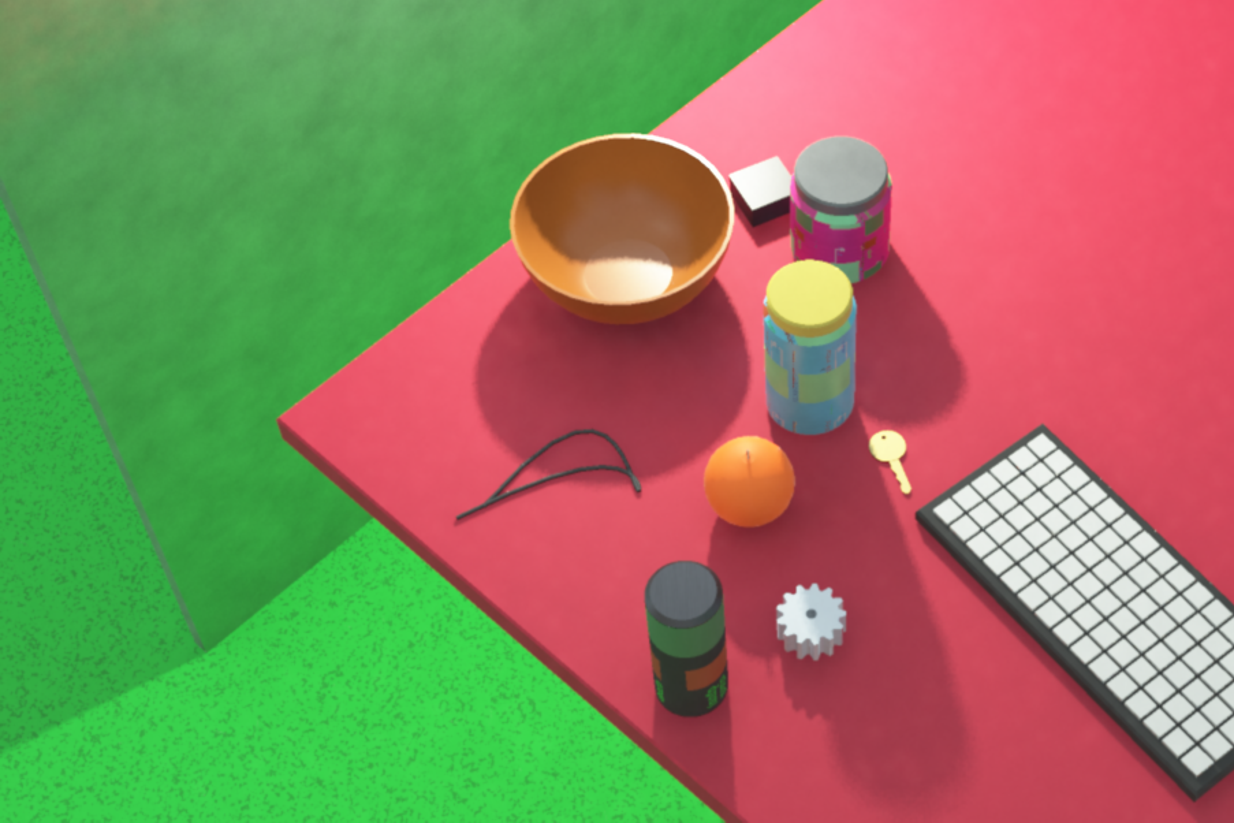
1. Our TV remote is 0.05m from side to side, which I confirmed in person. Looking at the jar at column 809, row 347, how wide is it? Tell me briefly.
About 0.07m.
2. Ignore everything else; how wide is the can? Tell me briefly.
I'd say 0.05m.
